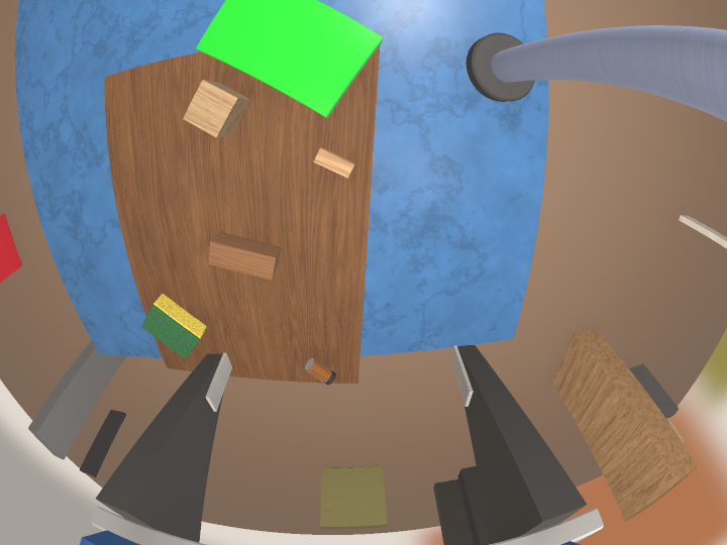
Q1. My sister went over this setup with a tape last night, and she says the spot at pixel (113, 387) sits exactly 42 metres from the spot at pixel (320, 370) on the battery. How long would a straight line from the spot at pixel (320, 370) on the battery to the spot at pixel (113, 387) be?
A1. I think there's been a mix-up: it looks like 2.207 metres, not 42 metres.

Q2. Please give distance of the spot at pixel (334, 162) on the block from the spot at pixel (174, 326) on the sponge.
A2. 0.348 metres

